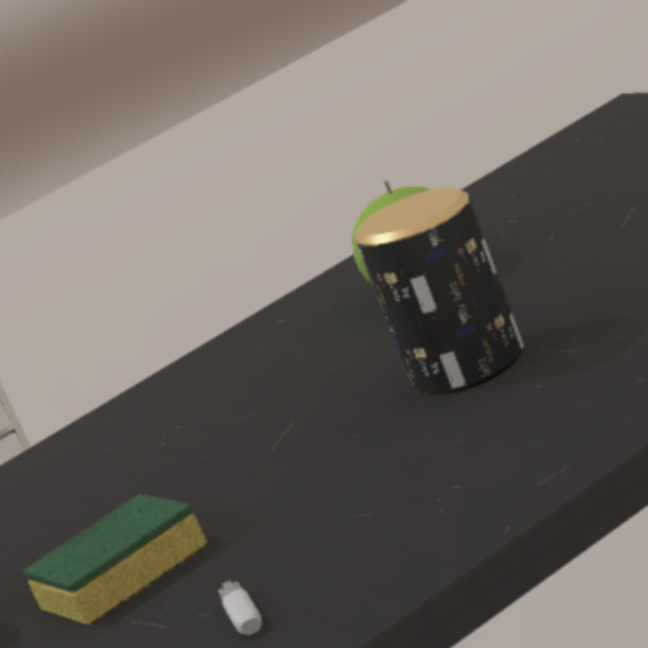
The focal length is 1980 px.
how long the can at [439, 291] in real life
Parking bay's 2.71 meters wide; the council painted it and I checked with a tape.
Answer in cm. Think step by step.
Depth ~ 121.5 cm
Edges: (405, 199), (474, 386)
Size in the image = sqrt((474 - 405)**2 + (386 - 199)**2) = 199 px
True size = depth * size in the image / focal length = 121.5 * 199 / 1980 = 12.2 cm
